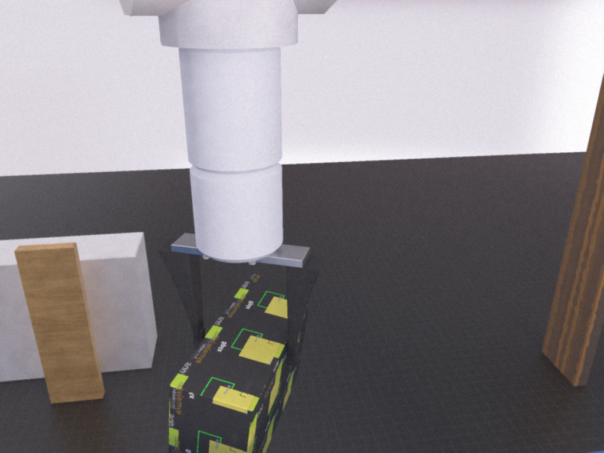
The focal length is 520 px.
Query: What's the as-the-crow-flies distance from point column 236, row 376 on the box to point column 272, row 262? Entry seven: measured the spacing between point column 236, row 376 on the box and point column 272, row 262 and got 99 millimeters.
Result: 99 millimeters.
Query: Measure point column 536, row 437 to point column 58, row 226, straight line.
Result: 3261 millimeters.
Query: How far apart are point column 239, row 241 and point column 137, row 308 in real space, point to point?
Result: 1877 millimeters.
